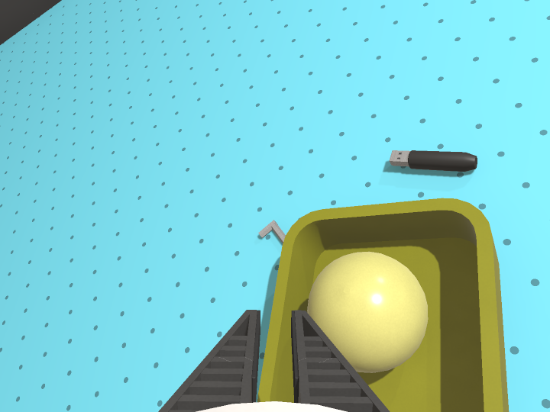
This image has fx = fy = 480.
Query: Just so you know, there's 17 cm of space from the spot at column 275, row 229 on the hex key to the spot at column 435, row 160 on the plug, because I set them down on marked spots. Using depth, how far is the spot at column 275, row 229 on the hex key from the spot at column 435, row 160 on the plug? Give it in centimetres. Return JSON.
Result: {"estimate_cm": 17}
